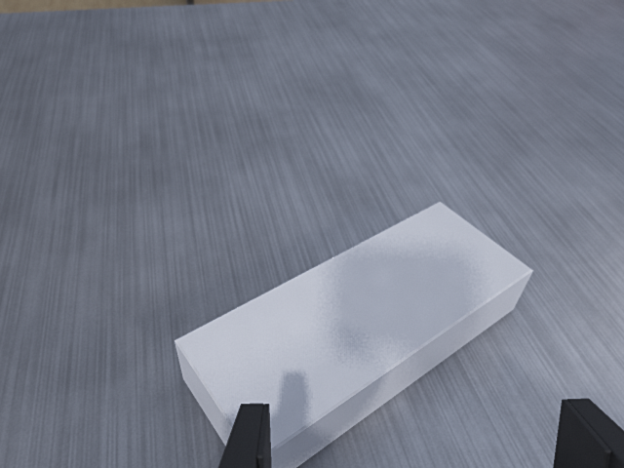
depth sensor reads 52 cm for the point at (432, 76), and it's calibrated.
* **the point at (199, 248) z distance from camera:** 33.5 cm
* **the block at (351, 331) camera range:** 25.1 cm
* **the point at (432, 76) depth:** 52 cm
